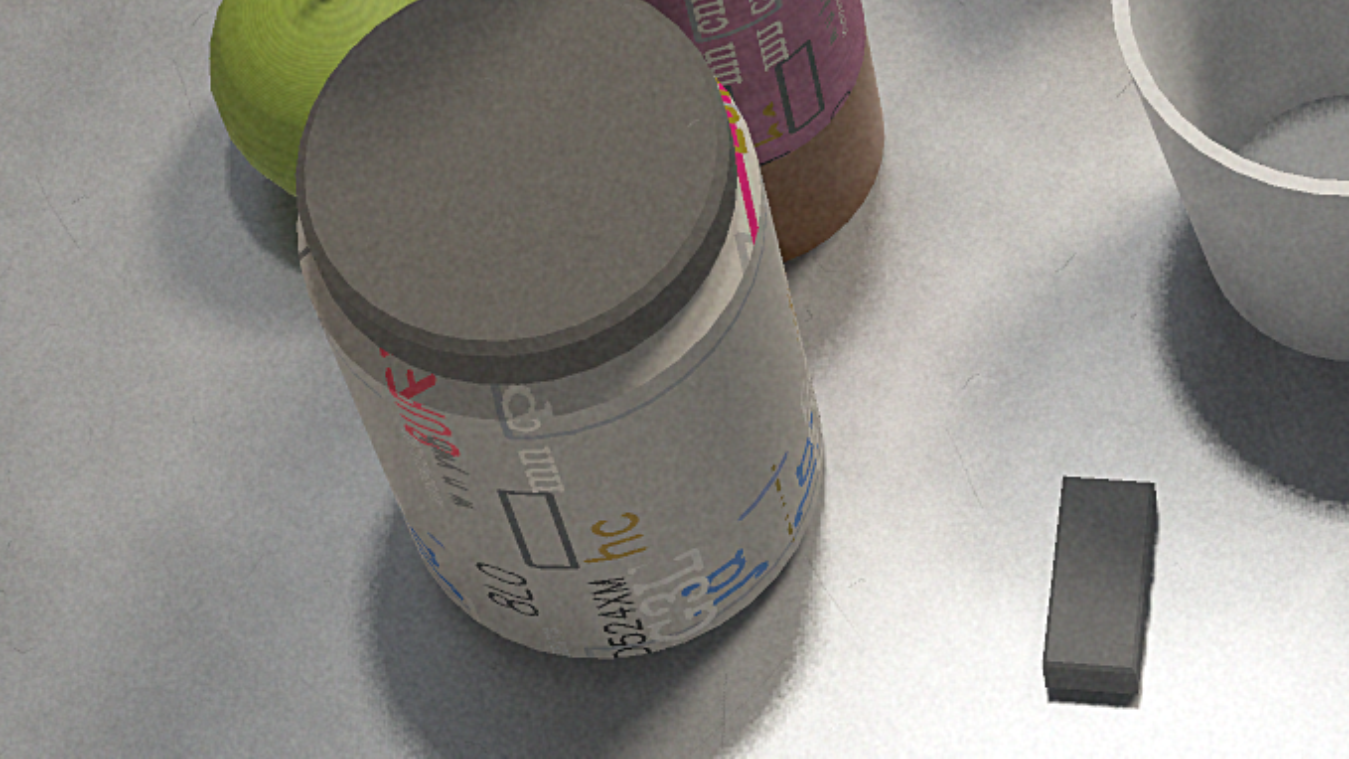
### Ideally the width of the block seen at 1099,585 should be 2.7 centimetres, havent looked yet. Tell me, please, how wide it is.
Approx. 1.8 centimetres.

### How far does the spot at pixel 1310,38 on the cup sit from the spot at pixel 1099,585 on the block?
Approx. 12 centimetres.

